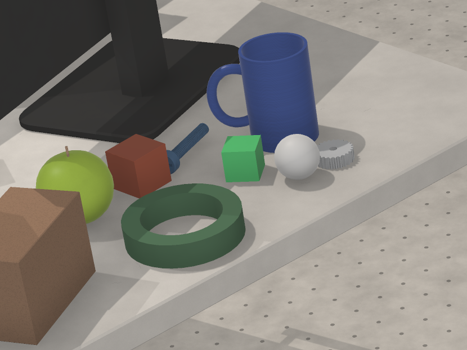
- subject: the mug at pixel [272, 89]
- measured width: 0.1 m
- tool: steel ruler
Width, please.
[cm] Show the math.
True size: about 10.0 cm, as given
So the width is 10.0 cm.
